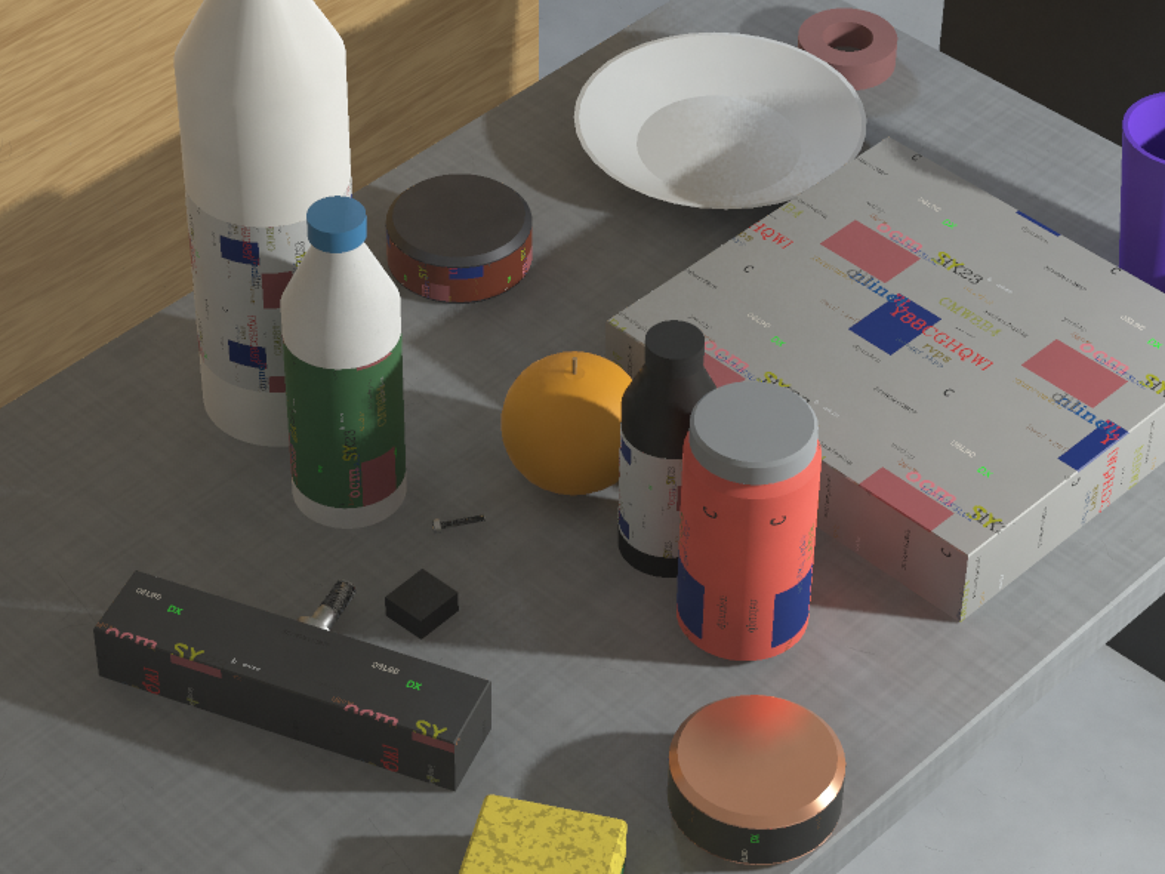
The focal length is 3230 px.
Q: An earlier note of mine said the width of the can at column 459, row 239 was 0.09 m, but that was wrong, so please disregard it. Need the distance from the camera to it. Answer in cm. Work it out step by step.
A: Actual size ≈ 8.3 cm
Endpoints: (387, 238), (532, 238)
Size in pixels = 532 − 387 = 145 px
Distance = focal length × actual size ÷ size in pixels = 3230 × 8.3 ÷ 145 = 184.9 cm
